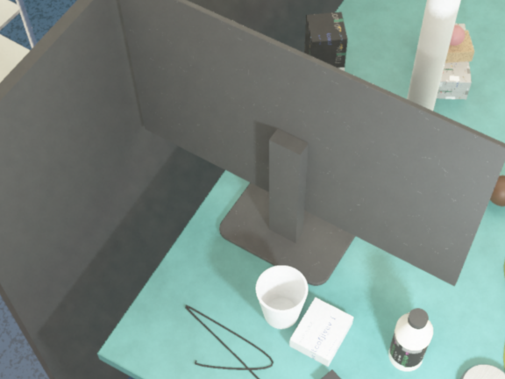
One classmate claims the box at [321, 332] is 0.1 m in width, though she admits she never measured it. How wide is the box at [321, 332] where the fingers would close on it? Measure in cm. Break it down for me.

Depth ≈ 141.4 cm
Opposite edges: (301, 320), (341, 342)
Size in the image = √((341 − 301)² + (342 − 320)²) = 46 px
Focal length ≈ 860 px
Real size = depth × size in the image / focal length = 141.4 × 46 / 860 = 7.6 cm
